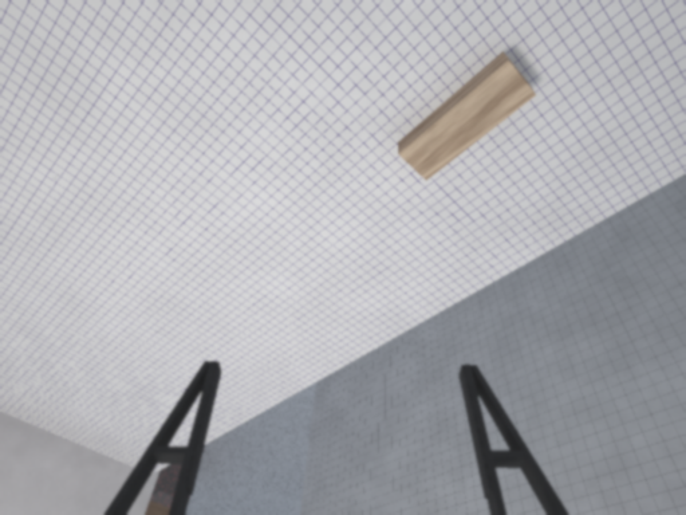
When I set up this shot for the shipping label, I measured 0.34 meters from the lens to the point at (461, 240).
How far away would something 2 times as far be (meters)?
That would be 0.68 meters.
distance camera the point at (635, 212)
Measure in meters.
The distance from the camera to the point at (635, 212) is 0.632 meters.
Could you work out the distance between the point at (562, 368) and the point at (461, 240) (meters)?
The 3D distance between the point at (562, 368) and the point at (461, 240) comes to 0.333 meters.
